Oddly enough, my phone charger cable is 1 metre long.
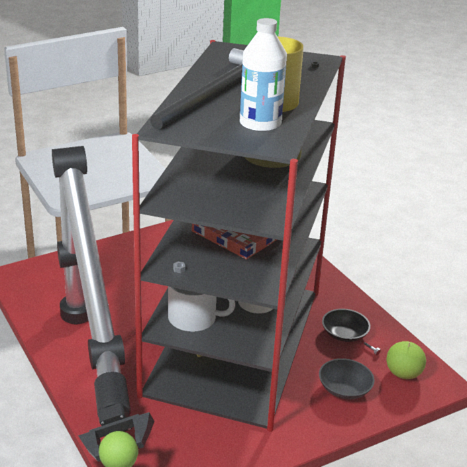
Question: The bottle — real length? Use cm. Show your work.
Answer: Distance from the camera ≈ 137.3 cm
Endpoints: (260, 130), (267, 18)
Span in the image = √((267 − 260)² + (130 − 18)²) = 112 px
Focal length ≈ 890 px
Real span = distance from the camera × span in the image ÷ focal length = 137.3 × 112 ÷ 890 = 17.3 cm
